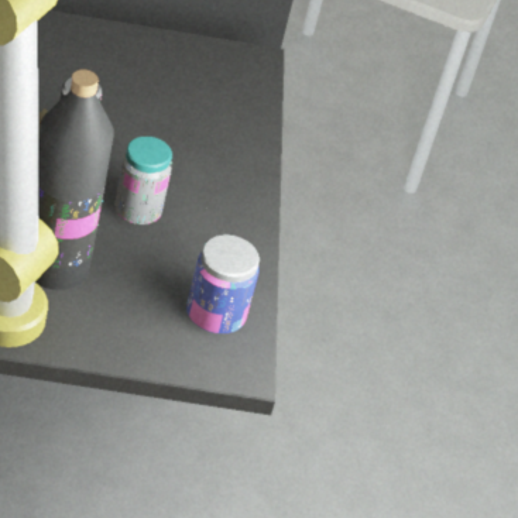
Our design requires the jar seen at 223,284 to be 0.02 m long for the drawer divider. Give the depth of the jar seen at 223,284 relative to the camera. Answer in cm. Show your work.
Actual size ≈ 12.2 cm
Opposite edges: (211, 330), (235, 235)
Size in the image = √((235 − 211)² + (330 − 235)²) = 98 px
Focal length ≈ 1740 px
Distance from the camera = focal length × actual size / size in the image = 1740 × 12.2 / 98 = 216.6 cm
